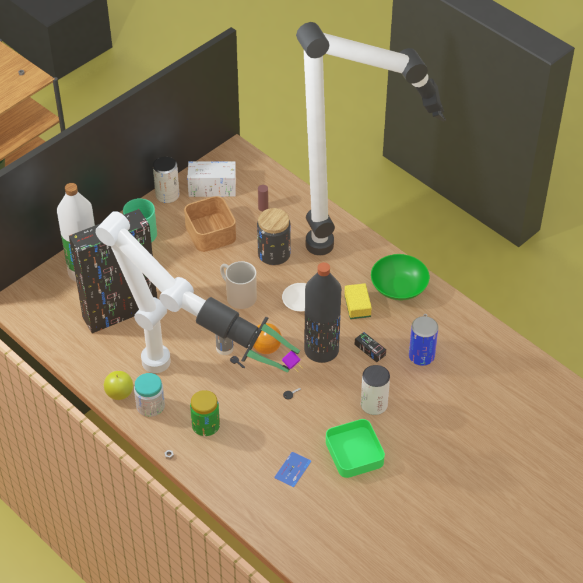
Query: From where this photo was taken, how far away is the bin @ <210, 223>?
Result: 3.95 metres
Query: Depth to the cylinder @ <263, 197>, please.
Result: 3.94 metres
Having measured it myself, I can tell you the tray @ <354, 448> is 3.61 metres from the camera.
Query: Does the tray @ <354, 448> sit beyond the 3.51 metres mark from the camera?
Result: yes
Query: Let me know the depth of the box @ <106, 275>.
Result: 3.72 metres
